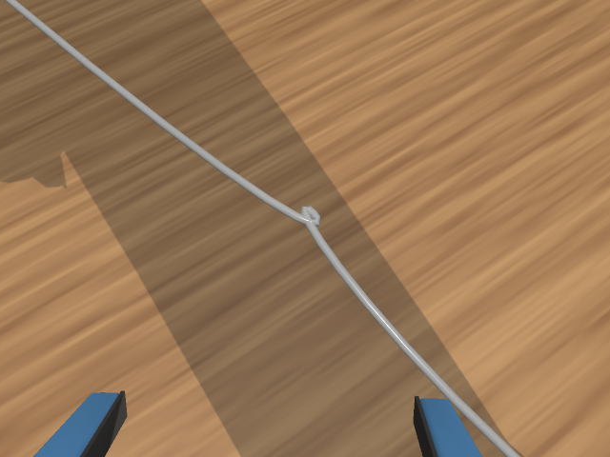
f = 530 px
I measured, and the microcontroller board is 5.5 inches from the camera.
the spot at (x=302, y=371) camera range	7 inches
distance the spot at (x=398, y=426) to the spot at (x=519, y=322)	2.3 inches
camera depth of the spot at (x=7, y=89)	8.5 inches
